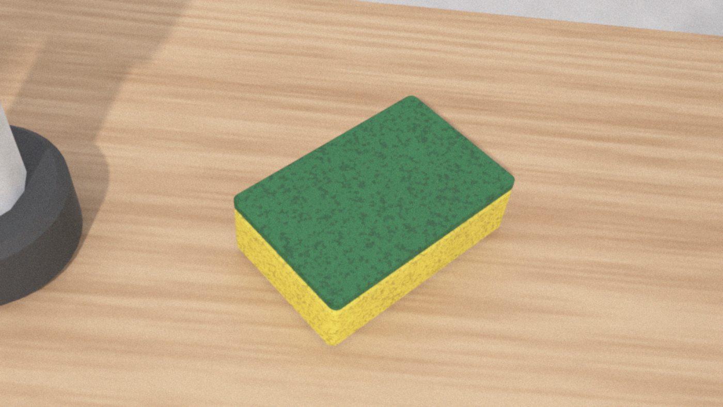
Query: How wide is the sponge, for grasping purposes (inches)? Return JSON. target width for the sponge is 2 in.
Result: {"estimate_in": 2.8}
